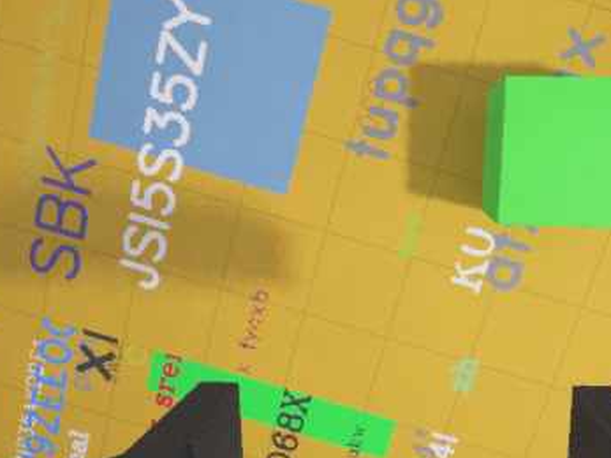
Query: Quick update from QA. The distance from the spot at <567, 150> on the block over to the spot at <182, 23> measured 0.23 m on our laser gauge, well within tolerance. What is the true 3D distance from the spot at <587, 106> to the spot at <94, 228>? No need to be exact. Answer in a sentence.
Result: Between the spot at <587, 106> and the spot at <94, 228>, the distance is 0.3 m.
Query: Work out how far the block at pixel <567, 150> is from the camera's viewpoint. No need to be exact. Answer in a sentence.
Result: In camera coordinates, the block at pixel <567, 150> has a depth of 0.22 m.
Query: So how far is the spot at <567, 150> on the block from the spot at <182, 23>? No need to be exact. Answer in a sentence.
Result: The Euclidean distance from the spot at <567, 150> on the block to the spot at <182, 23> measures 0.23 m.
